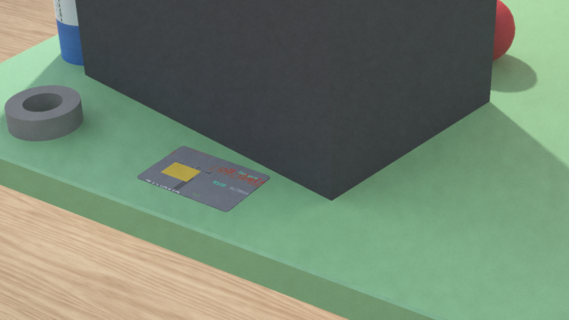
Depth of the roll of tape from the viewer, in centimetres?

79.7 cm from the camera.

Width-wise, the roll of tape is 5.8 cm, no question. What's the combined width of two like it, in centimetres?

That would be 11.6 cm.

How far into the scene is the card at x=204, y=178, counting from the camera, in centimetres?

It's 74.4 cm away.

